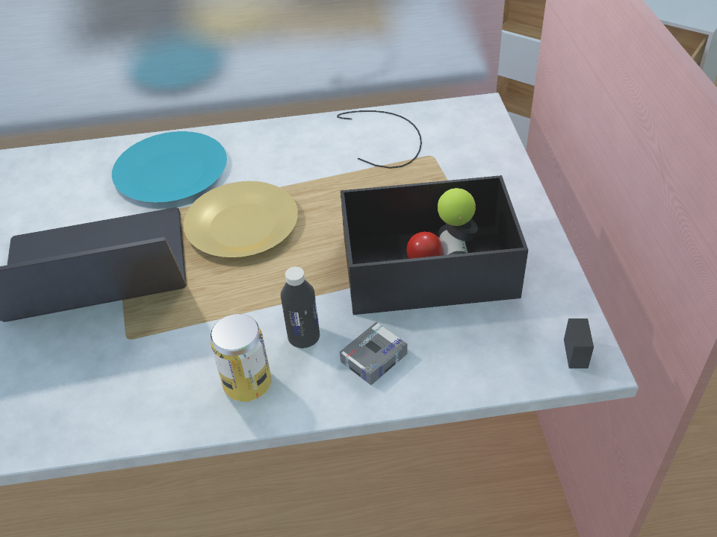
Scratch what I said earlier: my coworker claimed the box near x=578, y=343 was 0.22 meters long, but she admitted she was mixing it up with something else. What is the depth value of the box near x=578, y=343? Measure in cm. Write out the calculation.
True span ≈ 8.0 cm
Endpoints: (578, 318), (578, 368)
Apparent span = 368 - 318 = 50 px
Focal length ≈ 780 px
Distance = focal length * true span / apparent span = 780 * 8.0 / 50 = 124.8 cm
